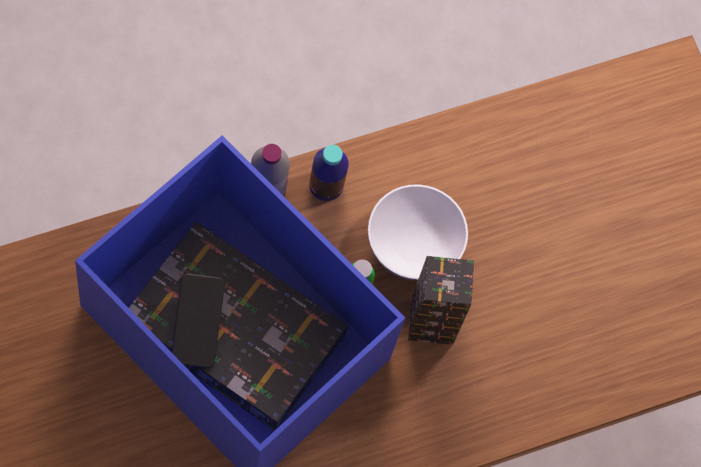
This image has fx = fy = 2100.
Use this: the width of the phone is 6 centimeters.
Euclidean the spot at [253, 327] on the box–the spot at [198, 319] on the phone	8 centimeters
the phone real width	6 centimeters
